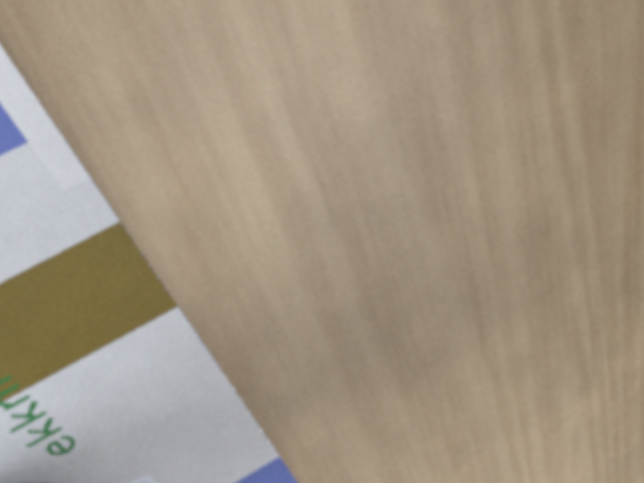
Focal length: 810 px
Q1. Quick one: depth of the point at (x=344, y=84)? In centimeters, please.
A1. The camera is 19.9 cm from the point at (x=344, y=84).

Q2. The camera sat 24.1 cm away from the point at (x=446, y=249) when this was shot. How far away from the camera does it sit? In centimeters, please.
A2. It's 24.1 cm, as stated.

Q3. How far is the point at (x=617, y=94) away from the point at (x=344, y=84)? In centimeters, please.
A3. Straight line: 8.9 cm.

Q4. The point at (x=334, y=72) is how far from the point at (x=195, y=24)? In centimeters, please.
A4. It comes to 3.5 cm.

